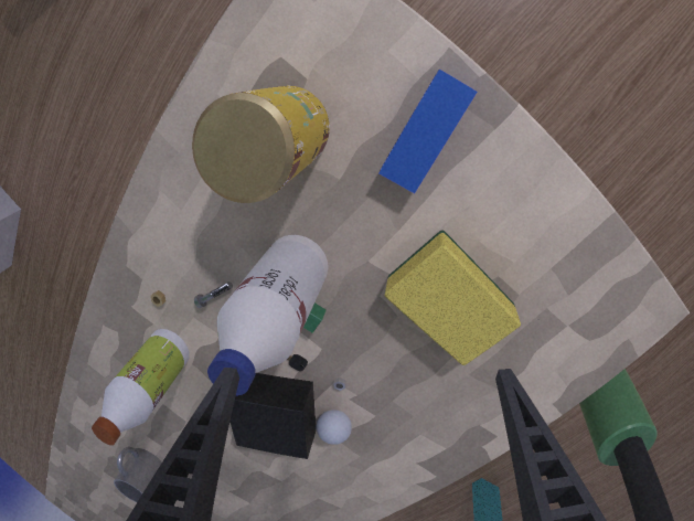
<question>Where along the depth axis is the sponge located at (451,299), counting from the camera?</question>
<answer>Approx. 0.356 meters.</answer>
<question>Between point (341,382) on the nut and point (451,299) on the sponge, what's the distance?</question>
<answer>Approx. 0.177 meters.</answer>
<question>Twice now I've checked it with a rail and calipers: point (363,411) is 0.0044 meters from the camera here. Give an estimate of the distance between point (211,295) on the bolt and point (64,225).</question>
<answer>Approx. 1.416 meters.</answer>
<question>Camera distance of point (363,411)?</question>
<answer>About 0.485 meters, going by the photo. Is 0.0044 meters a typo?</answer>
